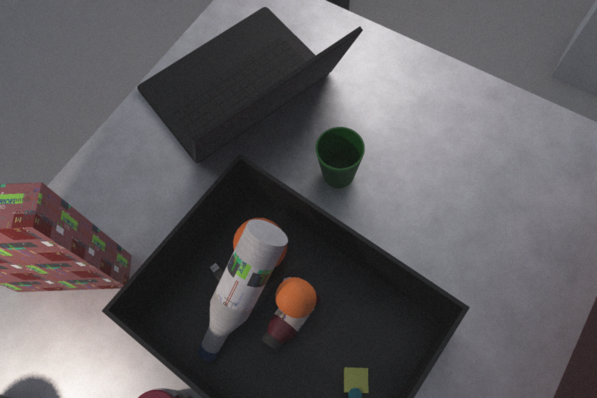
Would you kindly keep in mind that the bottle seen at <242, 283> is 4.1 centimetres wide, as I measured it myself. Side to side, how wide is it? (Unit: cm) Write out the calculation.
True size = 4.1 cm (as stated)
There's nothing to calculate: the width is 4.1 cm.
